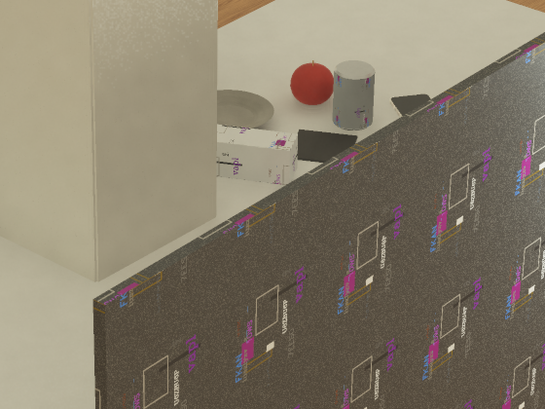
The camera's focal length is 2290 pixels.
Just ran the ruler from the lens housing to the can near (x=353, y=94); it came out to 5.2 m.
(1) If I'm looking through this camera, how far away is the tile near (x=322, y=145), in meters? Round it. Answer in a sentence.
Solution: In camera coordinates, the tile near (x=322, y=145) has a depth of 5.2 m.
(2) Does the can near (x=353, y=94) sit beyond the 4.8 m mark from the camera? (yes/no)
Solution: yes
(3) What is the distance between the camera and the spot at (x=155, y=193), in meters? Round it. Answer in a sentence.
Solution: The range from the camera to the spot at (x=155, y=193) is 4.7 m.
